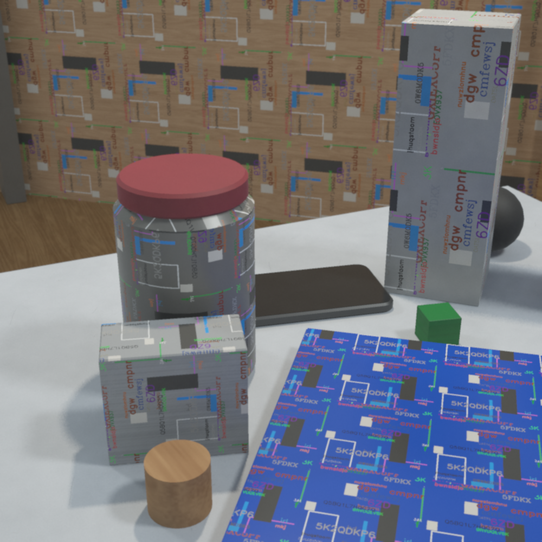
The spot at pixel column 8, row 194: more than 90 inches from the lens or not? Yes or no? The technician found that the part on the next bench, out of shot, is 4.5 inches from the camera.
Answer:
yes
